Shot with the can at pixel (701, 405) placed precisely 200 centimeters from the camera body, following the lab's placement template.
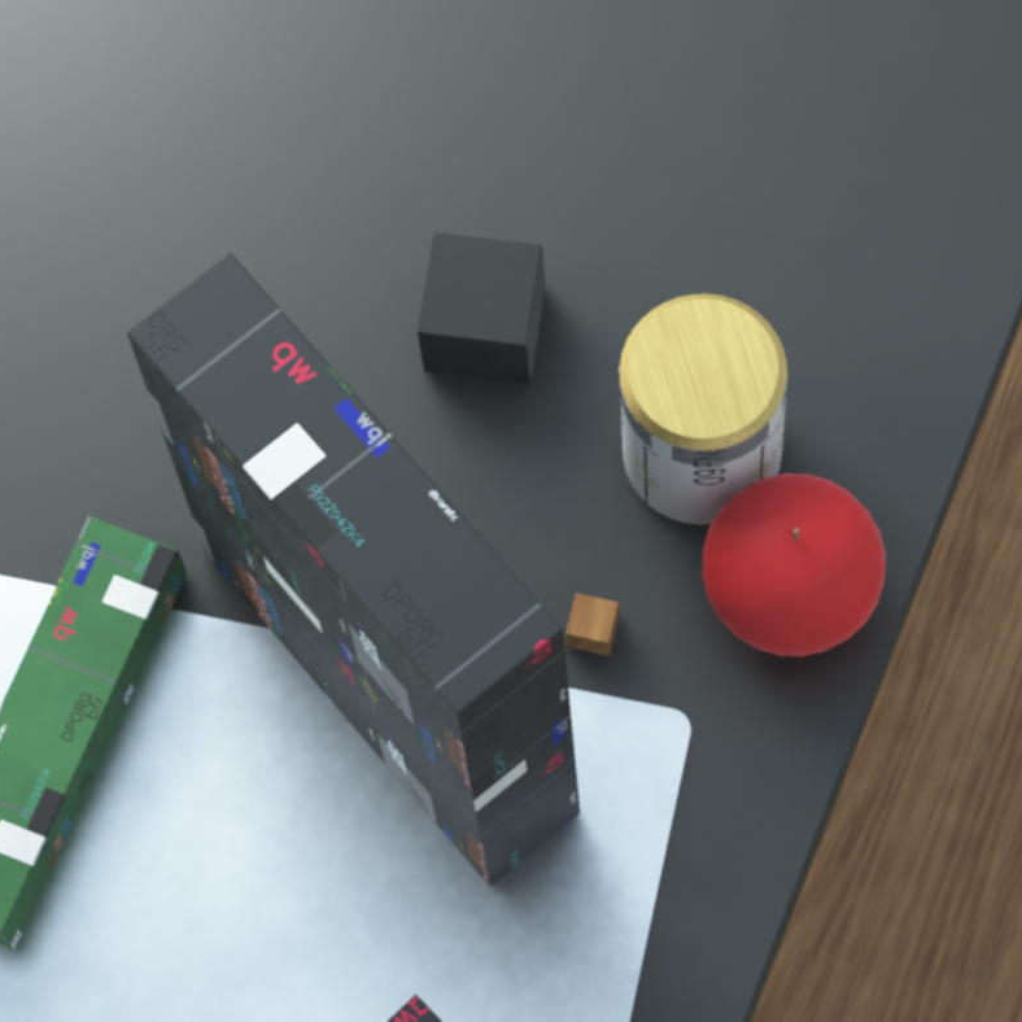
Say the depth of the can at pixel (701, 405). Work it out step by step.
Distance ≈ 200.0 cm (your figure)
There's nothing to calculate: the depth is 200.0 cm.
